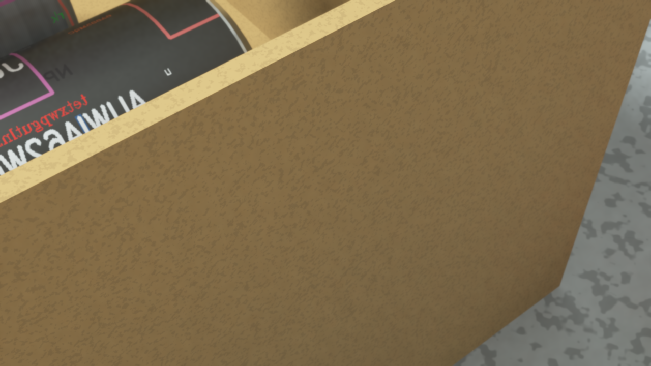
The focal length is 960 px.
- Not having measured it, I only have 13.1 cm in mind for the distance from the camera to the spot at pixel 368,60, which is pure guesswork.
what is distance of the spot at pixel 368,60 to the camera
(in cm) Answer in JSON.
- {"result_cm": 17.5}
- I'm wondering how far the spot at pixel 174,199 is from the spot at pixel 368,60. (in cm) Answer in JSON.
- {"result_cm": 4.4}
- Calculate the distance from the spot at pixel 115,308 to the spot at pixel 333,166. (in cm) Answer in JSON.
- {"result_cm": 5}
